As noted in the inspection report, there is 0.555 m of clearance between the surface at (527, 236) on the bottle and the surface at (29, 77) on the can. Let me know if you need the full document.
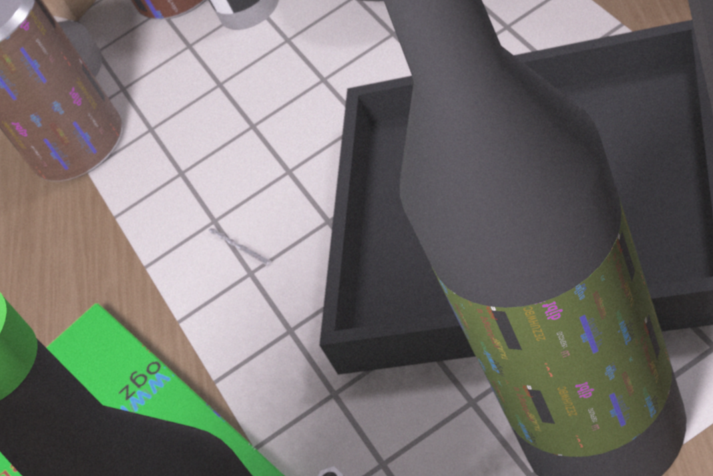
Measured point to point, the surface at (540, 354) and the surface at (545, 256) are 0.074 m apart.
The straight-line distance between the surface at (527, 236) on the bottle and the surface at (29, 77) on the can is 0.555 m.
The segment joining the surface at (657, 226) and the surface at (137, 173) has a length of 0.431 m.
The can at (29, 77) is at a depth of 1.058 m.
